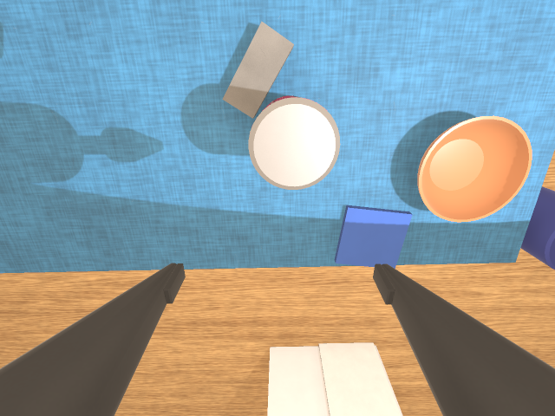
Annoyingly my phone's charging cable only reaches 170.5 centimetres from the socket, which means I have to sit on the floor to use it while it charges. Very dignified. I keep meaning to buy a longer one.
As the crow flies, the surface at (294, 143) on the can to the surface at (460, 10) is 22.9 centimetres.
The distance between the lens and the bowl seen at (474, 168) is 32.3 centimetres.
